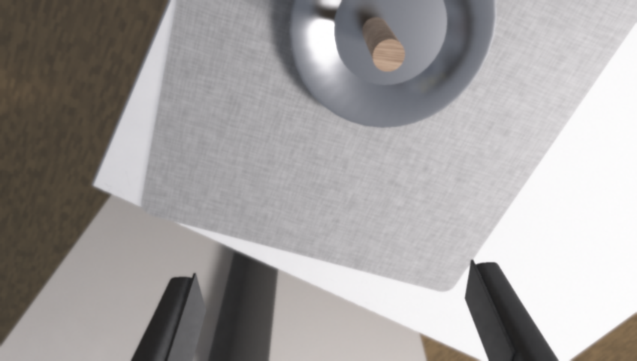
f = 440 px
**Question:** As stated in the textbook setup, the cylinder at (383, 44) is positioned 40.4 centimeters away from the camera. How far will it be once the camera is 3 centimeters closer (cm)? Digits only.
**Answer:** 37.4

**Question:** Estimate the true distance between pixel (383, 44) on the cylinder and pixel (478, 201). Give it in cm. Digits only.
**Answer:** 31.7

